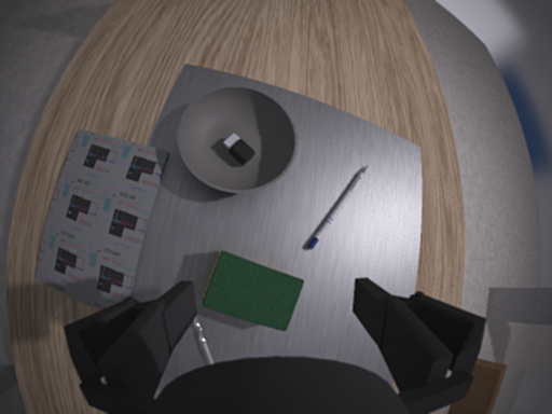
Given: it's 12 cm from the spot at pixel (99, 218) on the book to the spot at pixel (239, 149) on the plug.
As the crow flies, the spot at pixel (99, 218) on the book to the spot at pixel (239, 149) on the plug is 12 cm.
